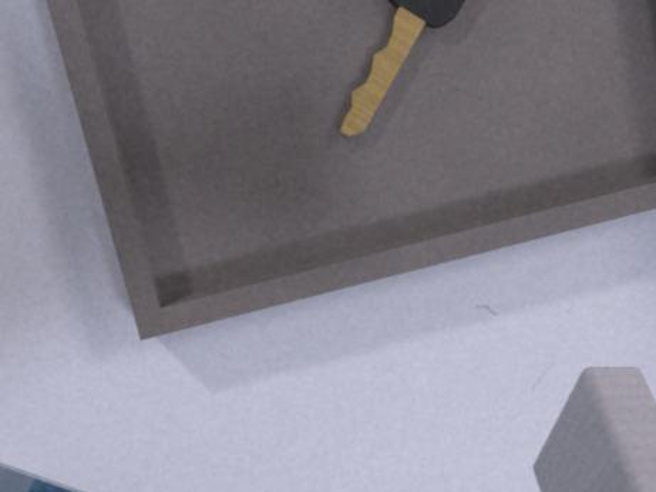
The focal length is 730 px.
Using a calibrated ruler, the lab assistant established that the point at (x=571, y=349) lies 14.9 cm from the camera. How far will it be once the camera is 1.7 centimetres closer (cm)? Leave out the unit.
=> 13.2
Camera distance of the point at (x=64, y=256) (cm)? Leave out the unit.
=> 13.1
